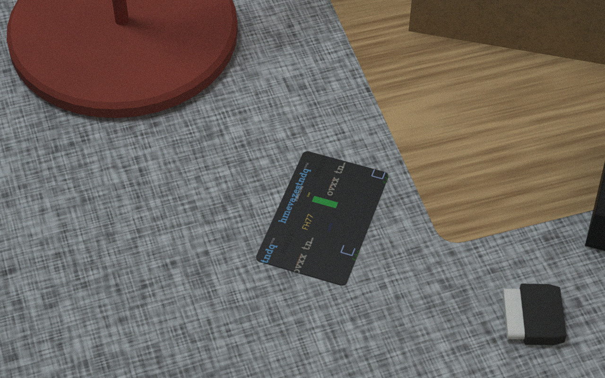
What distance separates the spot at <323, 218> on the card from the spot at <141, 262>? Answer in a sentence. Measured in 3D, the distance from the spot at <323, 218> on the card to the spot at <141, 262> is 10.7 cm.
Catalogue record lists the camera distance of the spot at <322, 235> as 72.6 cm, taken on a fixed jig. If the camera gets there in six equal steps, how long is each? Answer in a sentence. Going by the figure you gave, it's 12.1 cm.
